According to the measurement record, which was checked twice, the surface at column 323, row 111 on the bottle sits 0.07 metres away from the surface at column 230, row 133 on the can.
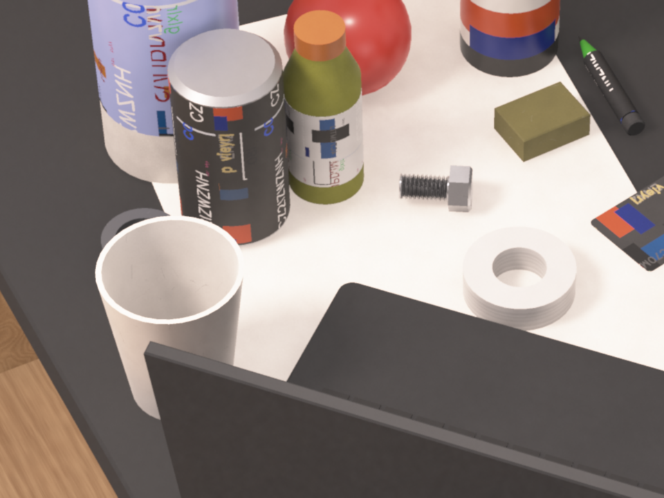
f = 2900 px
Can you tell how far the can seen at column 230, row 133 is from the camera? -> 1.72 metres
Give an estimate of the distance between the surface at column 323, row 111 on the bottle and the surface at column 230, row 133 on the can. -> 0.07 metres
